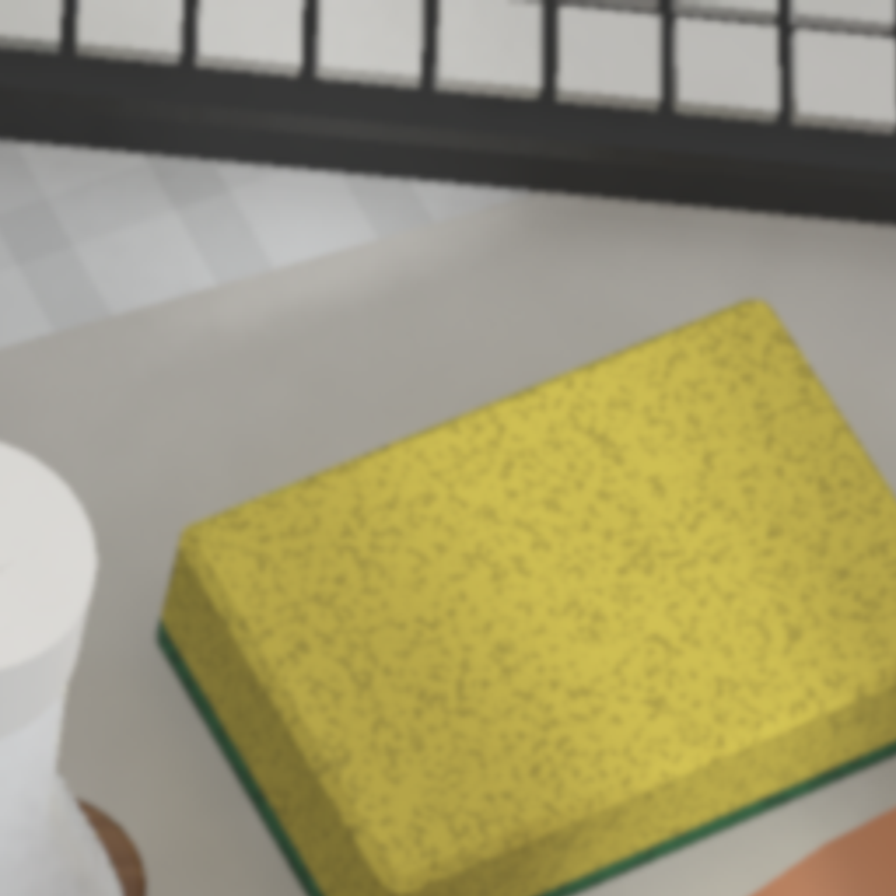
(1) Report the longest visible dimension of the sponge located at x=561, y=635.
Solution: 0.107 m.
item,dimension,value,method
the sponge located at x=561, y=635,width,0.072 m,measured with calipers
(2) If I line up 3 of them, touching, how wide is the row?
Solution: 0.216 m.
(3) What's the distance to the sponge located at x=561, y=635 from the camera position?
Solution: 0.918 m.
